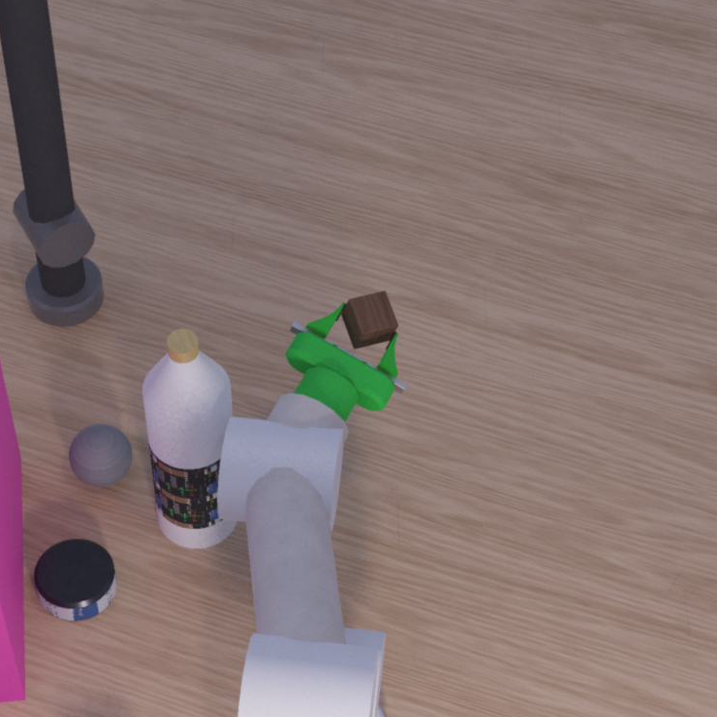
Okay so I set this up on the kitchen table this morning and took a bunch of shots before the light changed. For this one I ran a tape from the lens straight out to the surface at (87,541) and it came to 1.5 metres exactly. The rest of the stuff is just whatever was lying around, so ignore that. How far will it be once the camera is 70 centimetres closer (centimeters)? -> It works out to 80 centimetres.
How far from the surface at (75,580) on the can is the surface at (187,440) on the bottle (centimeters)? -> Taking depth into account, the surface at (187,440) on the bottle and the surface at (75,580) on the can are 16 centimetres apart.
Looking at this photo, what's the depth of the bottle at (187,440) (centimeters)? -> The distance between the lens and the bottle at (187,440) is 141 centimetres.
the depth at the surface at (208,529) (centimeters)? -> The scene depth at the surface at (208,529) is 151 centimetres.
